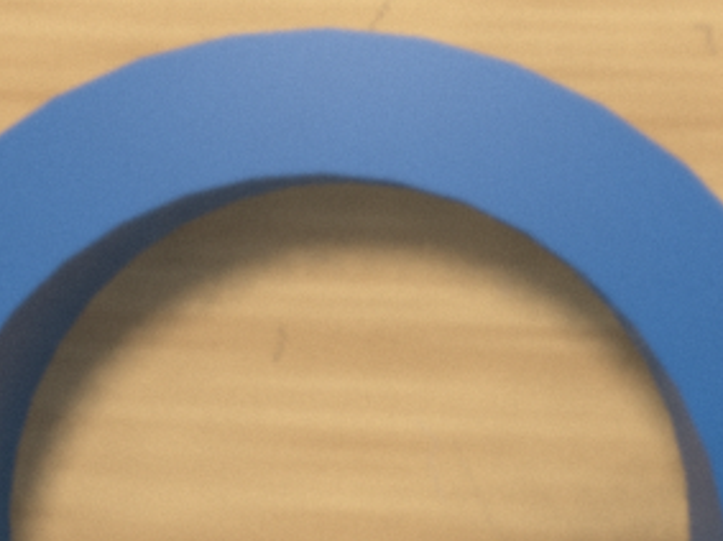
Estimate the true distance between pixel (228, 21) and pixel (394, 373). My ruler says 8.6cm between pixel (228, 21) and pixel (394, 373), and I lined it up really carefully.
8.6cm.
